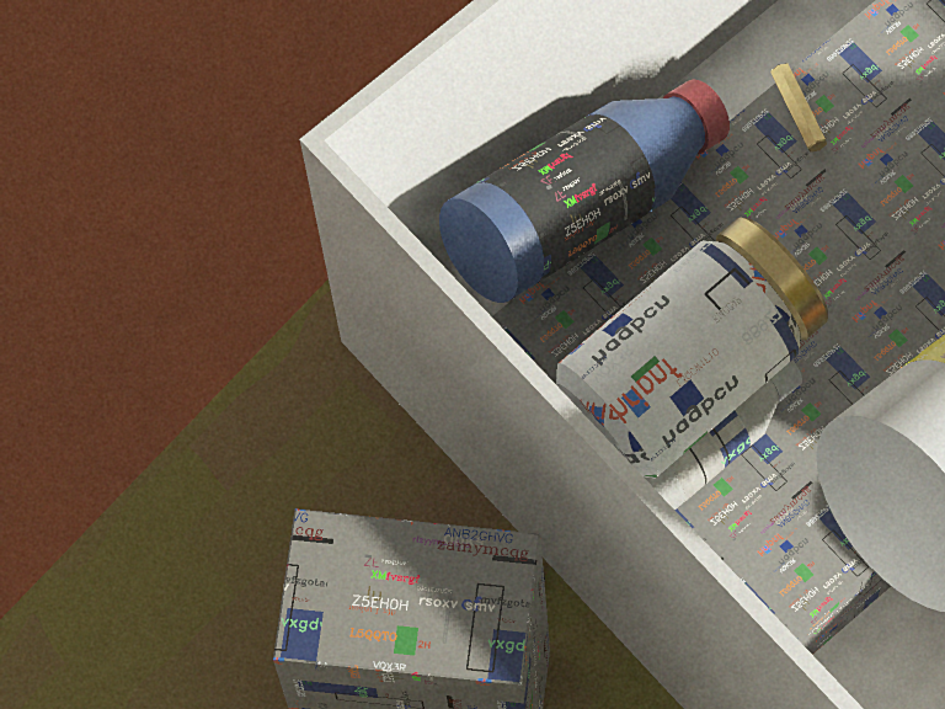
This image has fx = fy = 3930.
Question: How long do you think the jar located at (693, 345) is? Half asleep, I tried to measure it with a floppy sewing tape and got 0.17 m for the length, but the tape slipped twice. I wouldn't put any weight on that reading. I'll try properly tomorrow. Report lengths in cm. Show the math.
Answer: Depth ≈ 158.8 cm
Opposite edges: (598, 428), (794, 259)
Size in pixels = sqrt((794 - 598)^2 + (428 - 259)^2) = 259 px
True size = depth * size in pixels / focal length = 158.8 * 259 / 3930 = 10.5 cm
